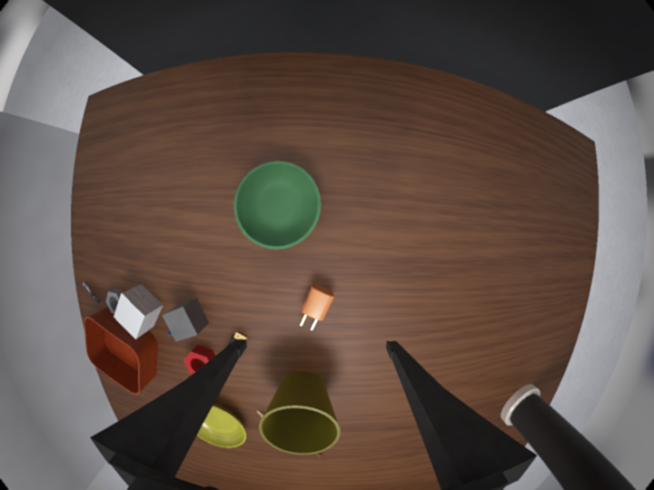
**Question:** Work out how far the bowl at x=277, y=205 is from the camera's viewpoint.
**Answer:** About 0.258 metres.

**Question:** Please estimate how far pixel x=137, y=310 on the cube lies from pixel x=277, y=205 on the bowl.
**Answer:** About 0.209 metres.

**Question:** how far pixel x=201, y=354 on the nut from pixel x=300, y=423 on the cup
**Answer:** About 0.15 metres.

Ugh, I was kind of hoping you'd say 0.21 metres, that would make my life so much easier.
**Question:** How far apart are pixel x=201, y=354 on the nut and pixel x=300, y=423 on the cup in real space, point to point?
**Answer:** About 0.15 metres.

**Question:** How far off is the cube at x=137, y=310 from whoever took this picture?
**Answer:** About 0.227 metres.

